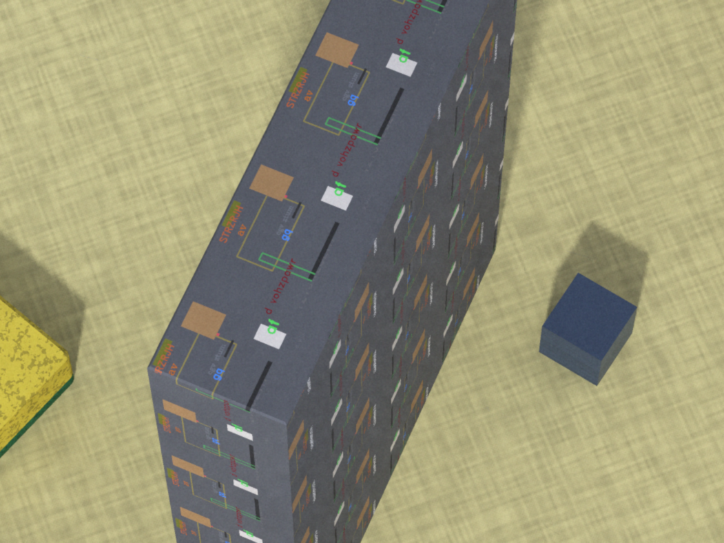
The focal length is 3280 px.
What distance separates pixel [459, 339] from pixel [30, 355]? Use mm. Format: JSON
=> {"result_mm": 189}
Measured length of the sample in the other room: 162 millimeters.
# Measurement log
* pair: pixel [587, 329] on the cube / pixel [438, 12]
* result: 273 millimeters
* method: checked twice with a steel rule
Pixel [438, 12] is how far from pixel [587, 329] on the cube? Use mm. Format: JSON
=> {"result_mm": 273}
